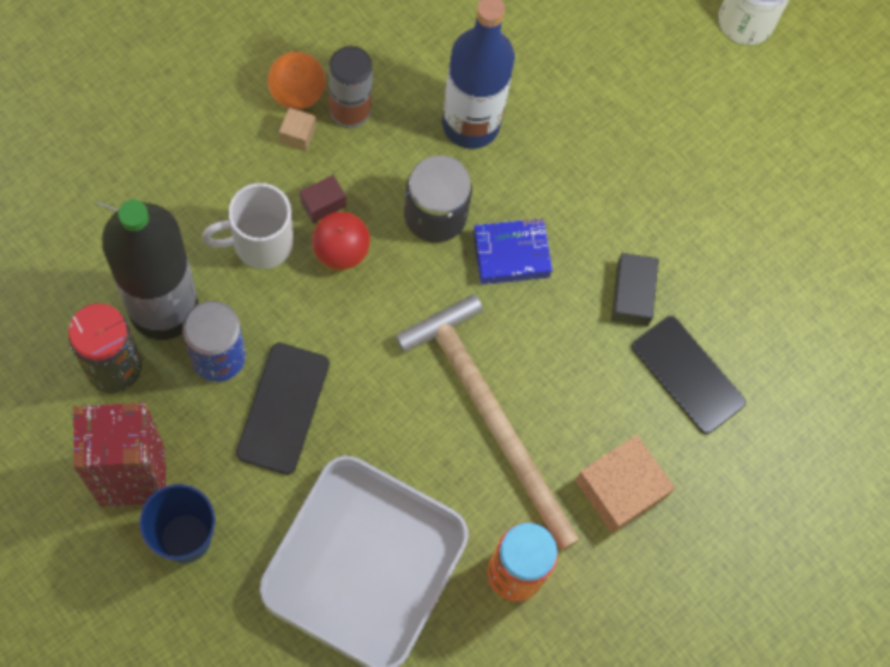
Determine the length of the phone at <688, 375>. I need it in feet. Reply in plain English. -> It comes to about 0.5 feet.
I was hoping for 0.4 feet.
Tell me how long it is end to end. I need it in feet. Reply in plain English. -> Approximately 0.5 feet.
